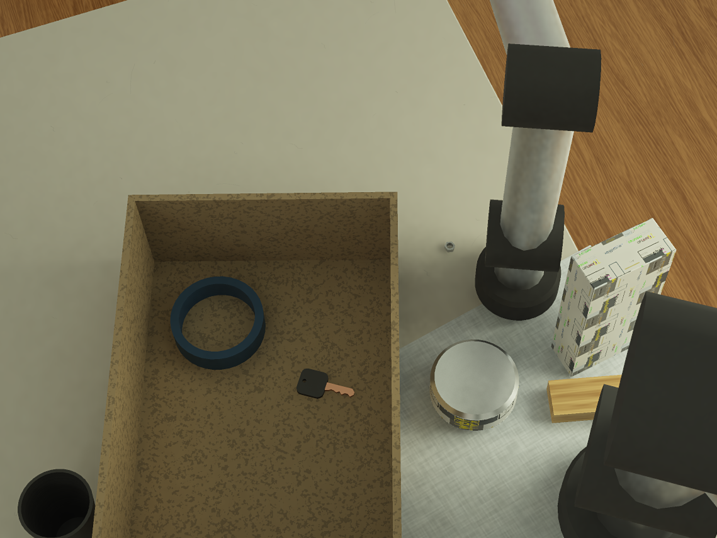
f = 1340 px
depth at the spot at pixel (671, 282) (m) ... 2.301
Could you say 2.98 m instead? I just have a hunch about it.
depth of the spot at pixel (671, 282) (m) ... 2.301
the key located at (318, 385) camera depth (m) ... 1.309
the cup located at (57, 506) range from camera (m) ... 1.224
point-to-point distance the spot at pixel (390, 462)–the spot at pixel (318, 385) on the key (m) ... 0.105
